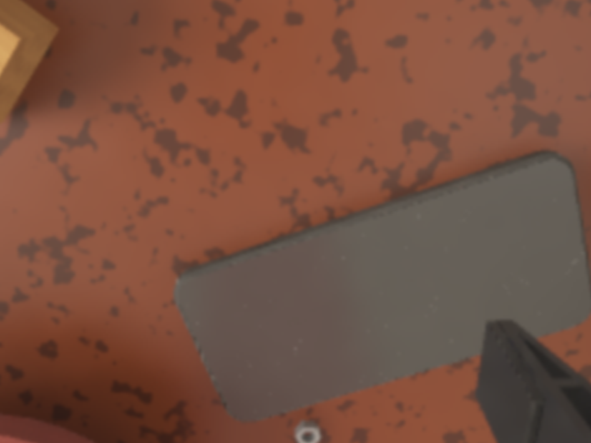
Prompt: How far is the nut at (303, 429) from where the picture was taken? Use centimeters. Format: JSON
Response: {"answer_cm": 27.2}

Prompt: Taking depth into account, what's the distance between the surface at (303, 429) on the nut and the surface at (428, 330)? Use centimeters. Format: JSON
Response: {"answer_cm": 7}

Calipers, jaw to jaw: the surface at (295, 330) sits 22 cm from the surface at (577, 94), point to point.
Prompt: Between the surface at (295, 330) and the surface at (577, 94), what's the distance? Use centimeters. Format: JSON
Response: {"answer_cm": 22}

